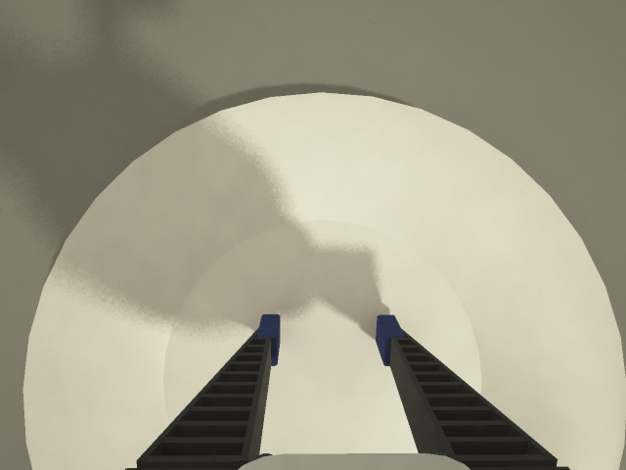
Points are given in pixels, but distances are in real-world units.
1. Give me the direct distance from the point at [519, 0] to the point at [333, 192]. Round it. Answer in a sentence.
Between the point at [519, 0] and the point at [333, 192], the distance is 5 inches.
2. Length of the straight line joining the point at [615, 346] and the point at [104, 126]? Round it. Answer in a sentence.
Taking depth into account, the point at [615, 346] and the point at [104, 126] are 9 inches apart.
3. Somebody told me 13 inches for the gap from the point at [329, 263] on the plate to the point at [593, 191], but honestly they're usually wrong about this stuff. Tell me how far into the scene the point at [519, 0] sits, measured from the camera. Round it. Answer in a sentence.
In camera coordinates, the point at [519, 0] has a depth of 7 inches.
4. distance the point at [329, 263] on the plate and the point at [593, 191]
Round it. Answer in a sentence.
The Euclidean distance from the point at [329, 263] on the plate to the point at [593, 191] measures 5 inches.
